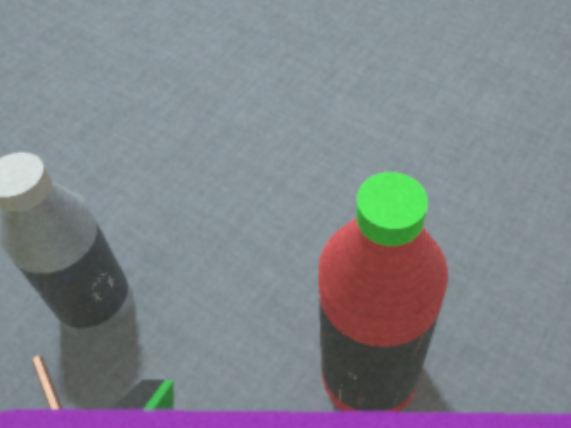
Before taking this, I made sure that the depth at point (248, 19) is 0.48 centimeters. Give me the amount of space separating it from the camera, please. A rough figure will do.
It looks closer to 64 centimeters, so I'd double-check that 0.48 centimeters.

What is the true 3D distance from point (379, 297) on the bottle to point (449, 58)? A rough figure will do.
39 centimeters

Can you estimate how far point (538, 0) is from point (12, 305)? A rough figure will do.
58 centimeters

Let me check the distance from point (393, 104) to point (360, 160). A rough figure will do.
7 centimeters

